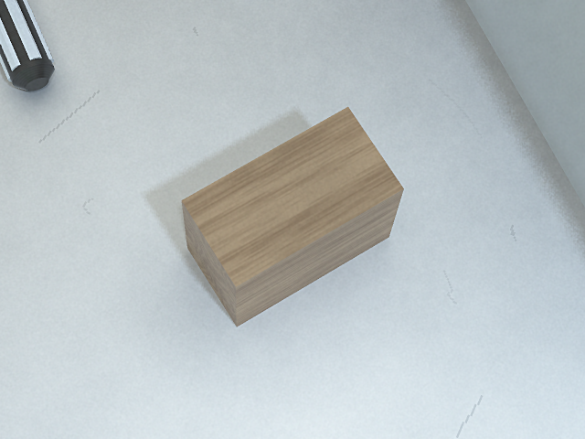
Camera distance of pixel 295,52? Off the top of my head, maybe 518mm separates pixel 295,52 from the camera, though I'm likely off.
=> about 440mm
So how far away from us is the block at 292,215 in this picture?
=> about 379mm
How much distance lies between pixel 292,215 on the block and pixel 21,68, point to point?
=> about 100mm
